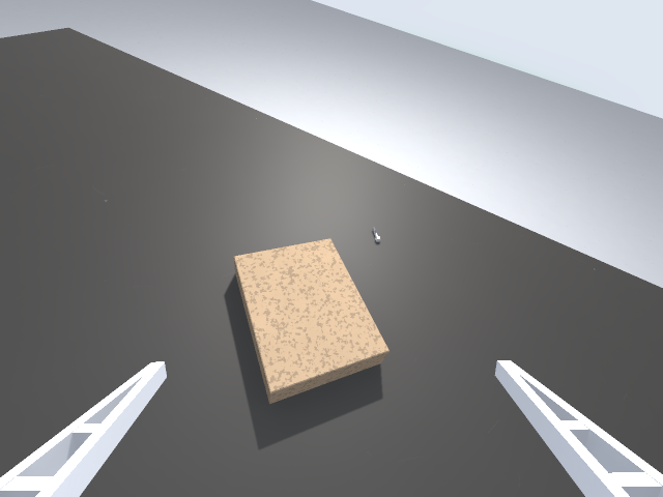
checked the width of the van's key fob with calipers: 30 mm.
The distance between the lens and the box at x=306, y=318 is 300 mm.
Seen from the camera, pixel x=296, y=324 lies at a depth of 294 mm.
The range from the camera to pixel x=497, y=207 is 1821 mm.
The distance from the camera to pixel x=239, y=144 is 526 mm.
